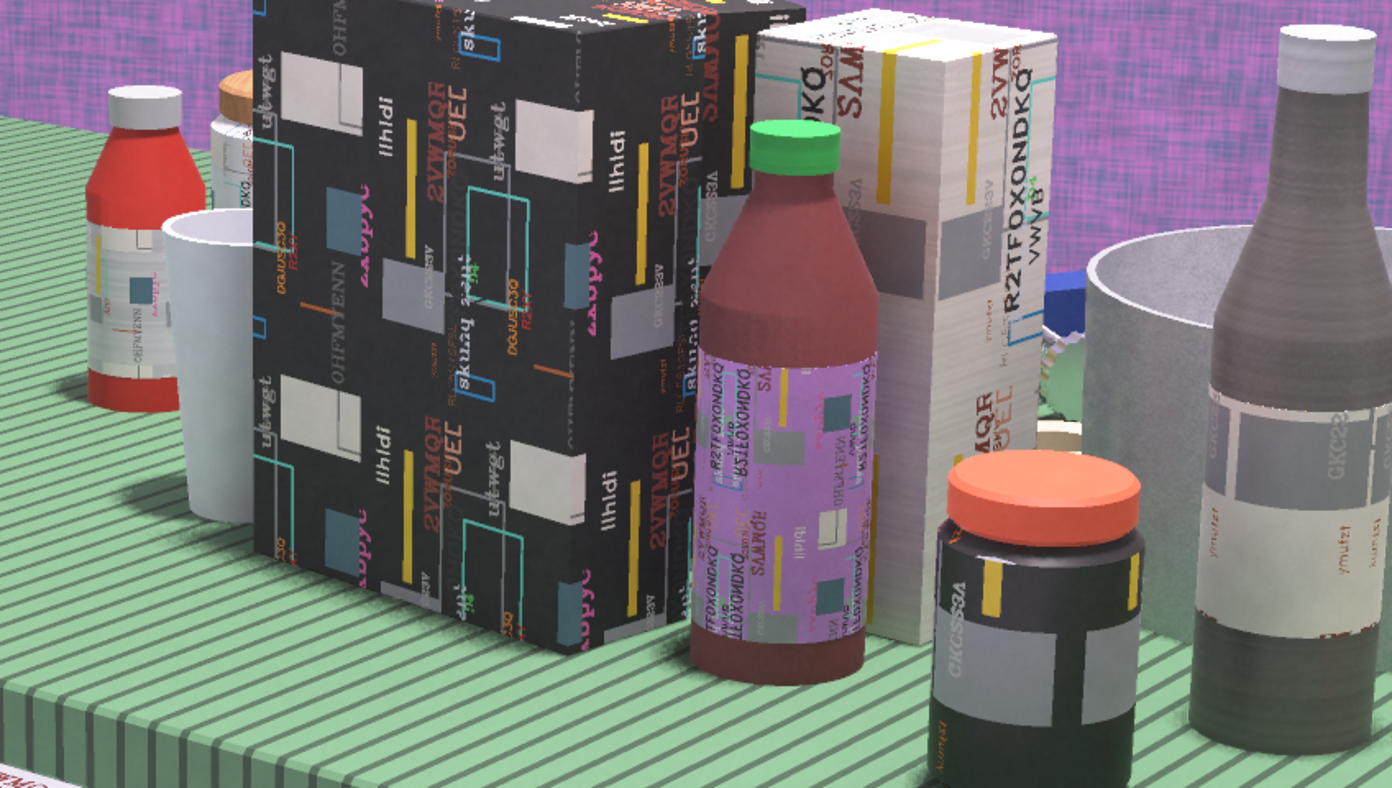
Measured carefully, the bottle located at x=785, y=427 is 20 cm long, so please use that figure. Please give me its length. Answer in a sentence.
The true length of the bottle located at x=785, y=427, not its pixel size, is 20 cm.

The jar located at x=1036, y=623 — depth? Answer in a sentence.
The depth at the jar located at x=1036, y=623 is 124 cm.

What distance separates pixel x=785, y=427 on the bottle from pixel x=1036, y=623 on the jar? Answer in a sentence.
The direct distance between pixel x=785, y=427 on the bottle and pixel x=1036, y=623 on the jar works out to 15.2 cm.

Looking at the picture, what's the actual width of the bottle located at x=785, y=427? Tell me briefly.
The bottle located at x=785, y=427 has a width of 6.2 cm.

